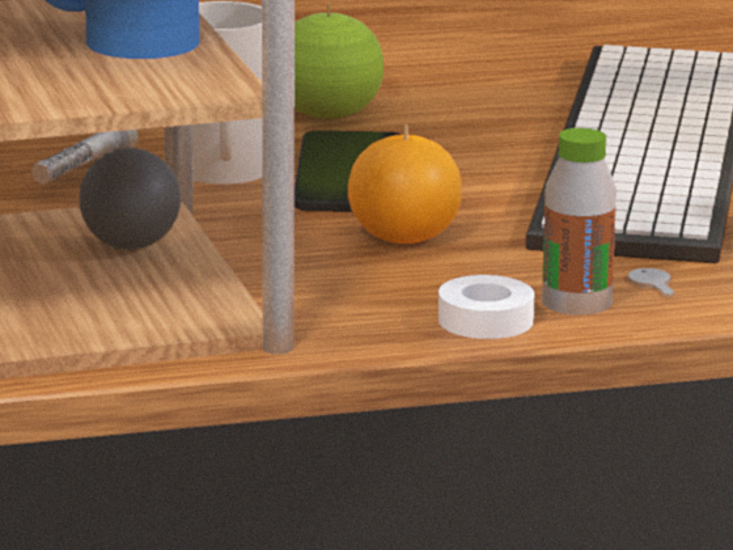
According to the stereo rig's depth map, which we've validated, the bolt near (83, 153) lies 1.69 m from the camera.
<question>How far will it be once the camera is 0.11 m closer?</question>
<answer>1.58 m.</answer>
